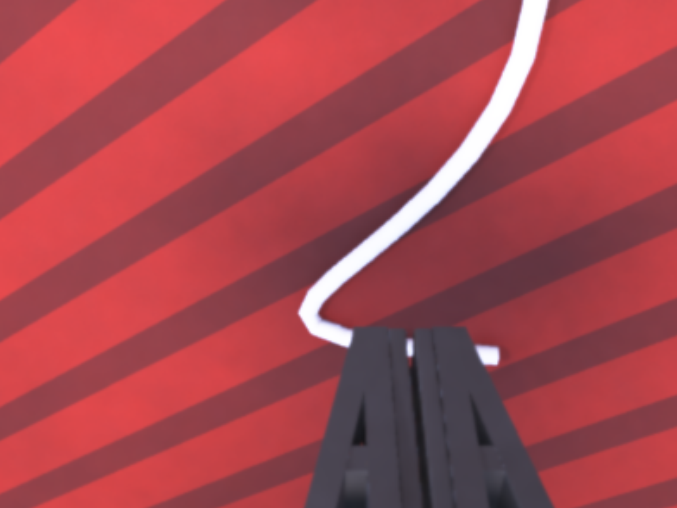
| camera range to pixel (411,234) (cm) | 26.7 |
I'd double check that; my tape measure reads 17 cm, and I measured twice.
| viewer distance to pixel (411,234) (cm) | 17 |
